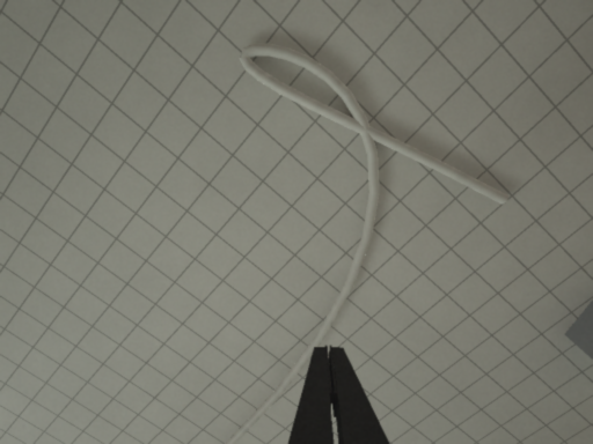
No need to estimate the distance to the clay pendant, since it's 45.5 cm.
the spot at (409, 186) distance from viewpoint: 17.2 cm
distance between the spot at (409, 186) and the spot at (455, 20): 7.5 cm
